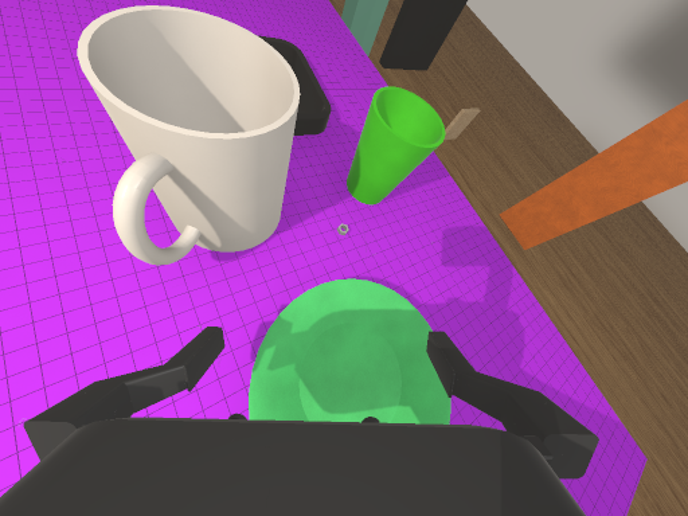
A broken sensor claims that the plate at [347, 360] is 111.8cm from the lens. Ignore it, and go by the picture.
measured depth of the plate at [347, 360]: 18.4cm
